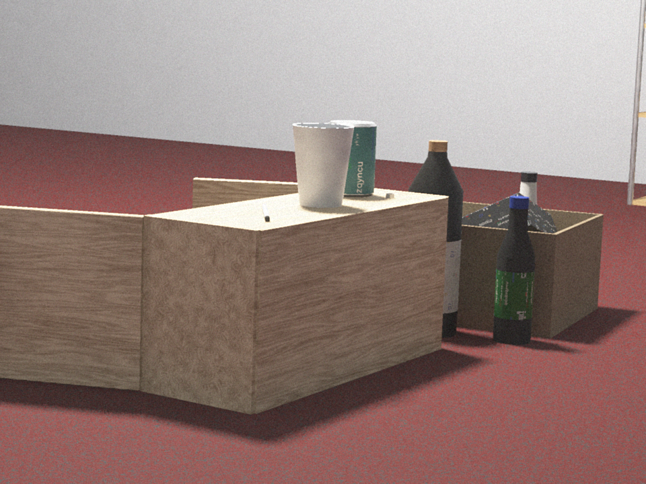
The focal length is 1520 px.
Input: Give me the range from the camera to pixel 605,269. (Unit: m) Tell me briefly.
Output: I'd say 3.15m.
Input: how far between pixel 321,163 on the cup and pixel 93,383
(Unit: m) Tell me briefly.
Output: approx 0.44m
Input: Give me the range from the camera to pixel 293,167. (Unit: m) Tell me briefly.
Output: About 4.94m.
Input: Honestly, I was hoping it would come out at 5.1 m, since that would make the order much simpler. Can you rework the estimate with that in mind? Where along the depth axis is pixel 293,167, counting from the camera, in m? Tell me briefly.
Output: Pixel 293,167 sits about 4.94m away.
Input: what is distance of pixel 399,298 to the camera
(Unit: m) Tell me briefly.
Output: Somewhere near 2.21m.
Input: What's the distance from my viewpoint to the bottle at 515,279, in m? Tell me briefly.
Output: The bottle at 515,279 sits about 2.38m away.
